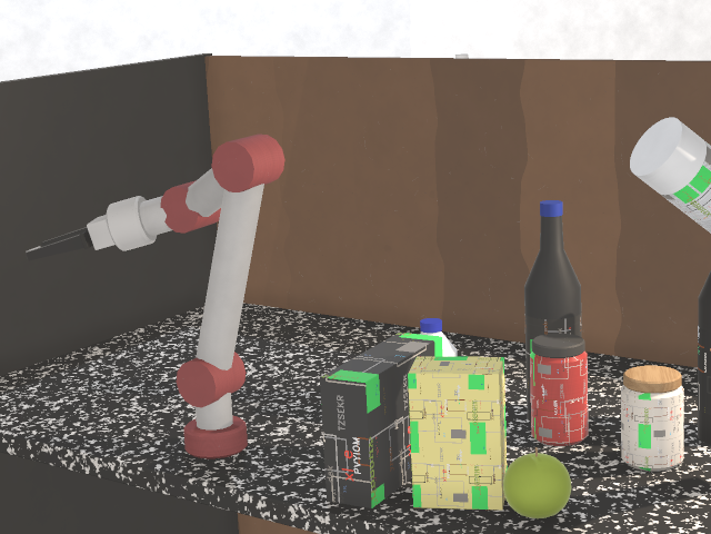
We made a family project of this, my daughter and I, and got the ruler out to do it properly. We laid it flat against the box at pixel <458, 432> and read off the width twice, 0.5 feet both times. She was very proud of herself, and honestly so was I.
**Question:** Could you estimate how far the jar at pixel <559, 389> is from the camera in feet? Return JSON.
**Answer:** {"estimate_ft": 8.3}

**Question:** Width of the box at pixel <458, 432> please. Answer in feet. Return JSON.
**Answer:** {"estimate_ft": 0.5}

